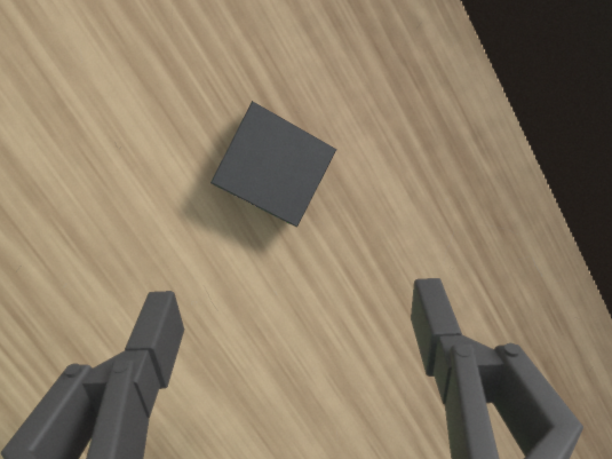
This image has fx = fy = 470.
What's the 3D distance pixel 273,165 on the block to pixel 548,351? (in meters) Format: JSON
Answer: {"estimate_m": 0.273}
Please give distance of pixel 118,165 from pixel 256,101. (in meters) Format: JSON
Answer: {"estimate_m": 0.098}
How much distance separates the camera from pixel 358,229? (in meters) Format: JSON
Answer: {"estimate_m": 0.337}
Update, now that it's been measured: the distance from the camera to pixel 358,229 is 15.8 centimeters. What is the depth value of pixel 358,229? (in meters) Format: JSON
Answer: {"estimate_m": 0.158}
